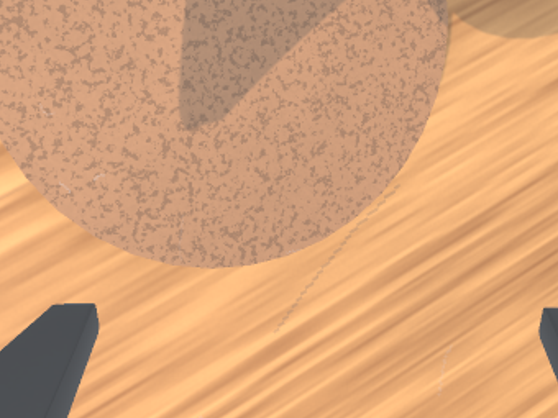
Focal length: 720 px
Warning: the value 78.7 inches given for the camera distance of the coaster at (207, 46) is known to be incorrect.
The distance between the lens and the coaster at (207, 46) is 5.3 inches.
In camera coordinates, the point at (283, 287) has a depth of 6.2 inches.
